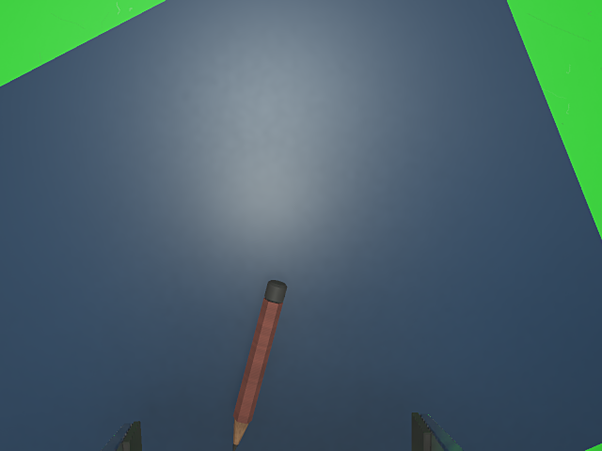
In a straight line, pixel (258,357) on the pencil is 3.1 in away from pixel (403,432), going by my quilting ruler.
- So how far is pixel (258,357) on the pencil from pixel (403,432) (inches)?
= 3.1
